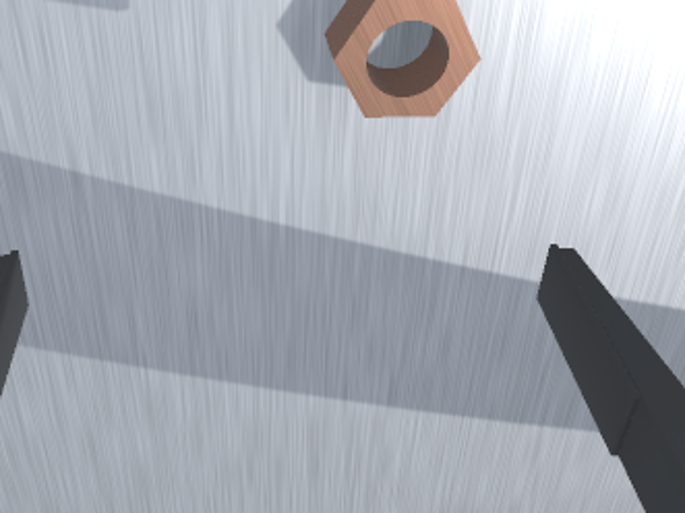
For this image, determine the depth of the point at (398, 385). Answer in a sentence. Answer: The camera sees the point at (398, 385) at a depth of 36 cm.
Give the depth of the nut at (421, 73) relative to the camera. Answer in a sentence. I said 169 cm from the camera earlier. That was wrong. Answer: The depth of the nut at (421, 73) is 26 cm.
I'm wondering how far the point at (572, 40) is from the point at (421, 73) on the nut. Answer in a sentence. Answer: The direct distance between the point at (421, 73) on the nut and the point at (572, 40) works out to 5 cm.
